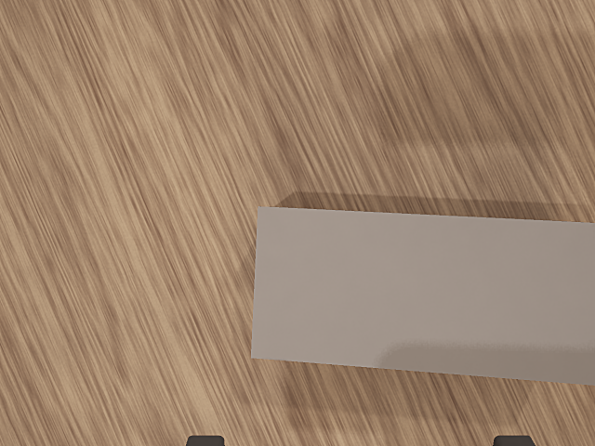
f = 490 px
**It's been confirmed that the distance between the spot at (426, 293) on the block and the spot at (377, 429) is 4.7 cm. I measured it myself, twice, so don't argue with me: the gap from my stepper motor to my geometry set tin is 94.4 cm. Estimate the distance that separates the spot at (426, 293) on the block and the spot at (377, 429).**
4.7 cm.

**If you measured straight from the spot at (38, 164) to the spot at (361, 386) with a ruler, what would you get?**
10.6 cm.

